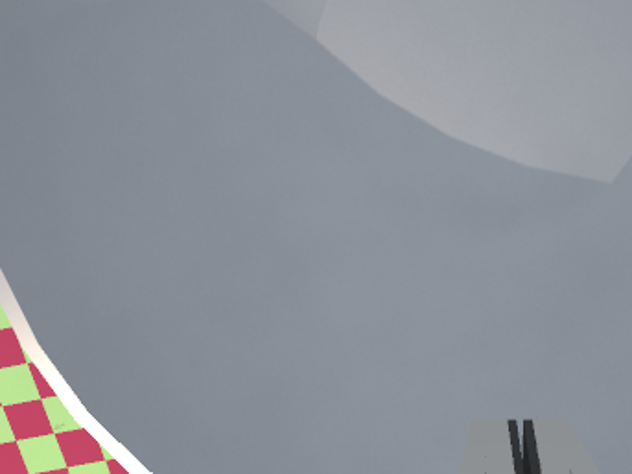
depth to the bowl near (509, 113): 0.237 metres.
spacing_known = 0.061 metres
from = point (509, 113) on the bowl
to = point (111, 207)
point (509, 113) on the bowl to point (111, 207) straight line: 0.061 metres.
